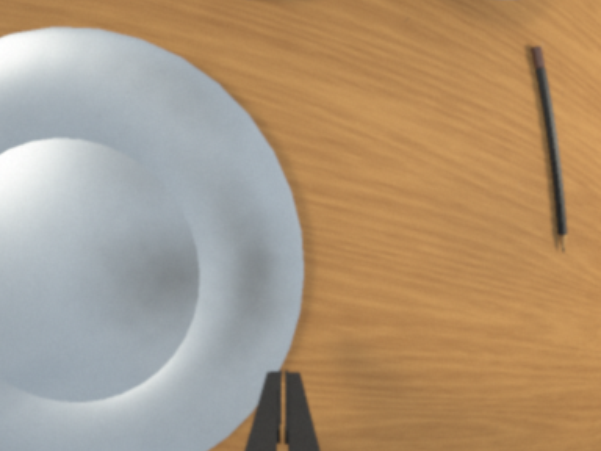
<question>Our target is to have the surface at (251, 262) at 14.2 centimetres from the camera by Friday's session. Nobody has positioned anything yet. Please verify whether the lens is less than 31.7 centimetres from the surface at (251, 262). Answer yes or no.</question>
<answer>Yes</answer>
